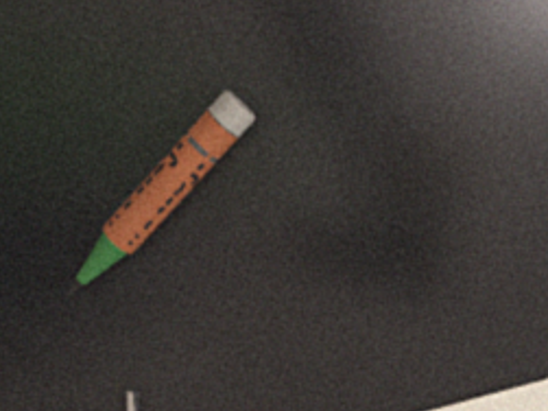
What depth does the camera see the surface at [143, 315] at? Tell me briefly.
The camera is separated from the surface at [143, 315] by 379 mm.
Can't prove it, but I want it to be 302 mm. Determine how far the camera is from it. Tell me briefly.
The camera sees the surface at [143, 315] at a depth of 379 mm.
